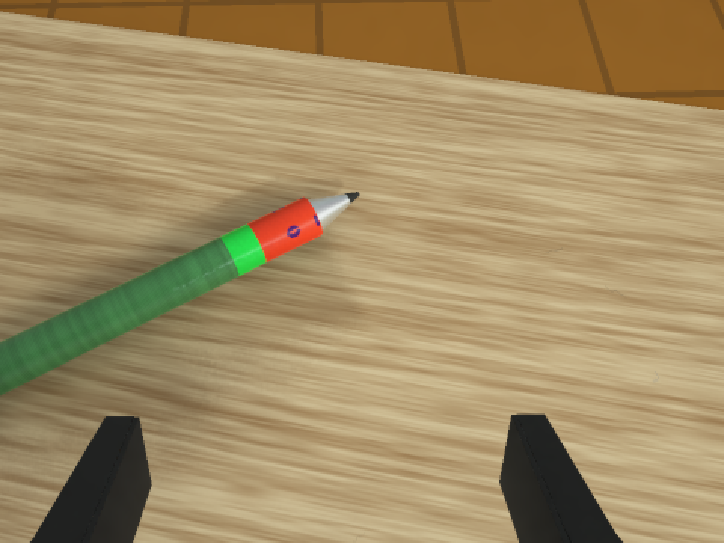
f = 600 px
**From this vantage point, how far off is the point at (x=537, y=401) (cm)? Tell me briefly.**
Around 15.8 centimeters.

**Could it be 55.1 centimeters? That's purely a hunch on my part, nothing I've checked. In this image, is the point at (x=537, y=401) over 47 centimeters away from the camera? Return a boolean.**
False

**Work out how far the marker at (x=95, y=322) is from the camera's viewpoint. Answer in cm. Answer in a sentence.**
It's about 15 centimeters away.

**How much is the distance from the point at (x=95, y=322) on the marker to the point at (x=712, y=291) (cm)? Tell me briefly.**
Estimated: 16.8 centimeters.

